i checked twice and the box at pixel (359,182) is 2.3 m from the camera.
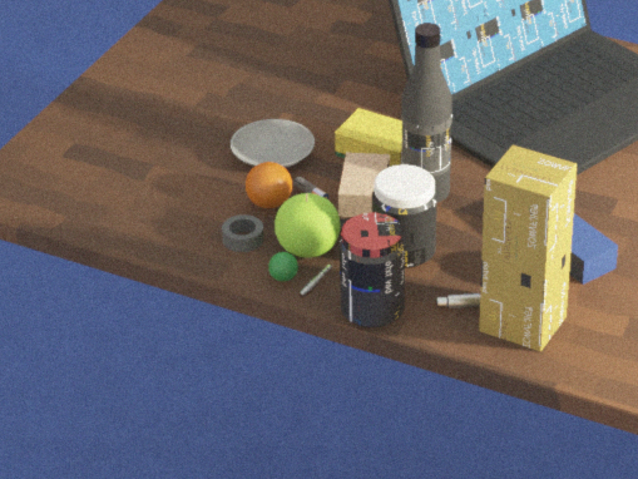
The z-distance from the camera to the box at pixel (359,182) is 2.3 m.
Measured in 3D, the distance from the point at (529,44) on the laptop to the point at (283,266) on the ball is 0.5 m.
